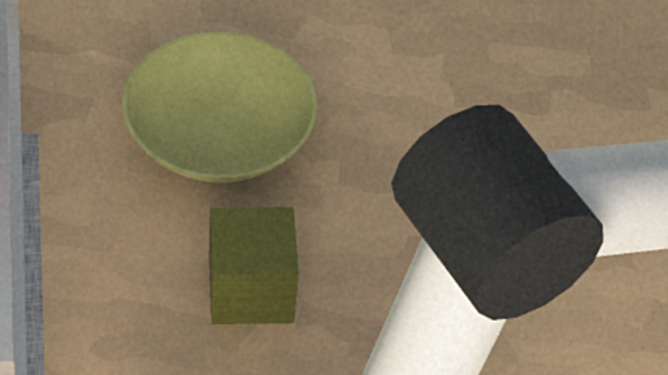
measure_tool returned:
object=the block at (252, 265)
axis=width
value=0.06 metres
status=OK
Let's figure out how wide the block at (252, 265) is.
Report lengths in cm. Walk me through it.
Physical span ≈ 6.0 cm (given)
Answer: 6.0 cm
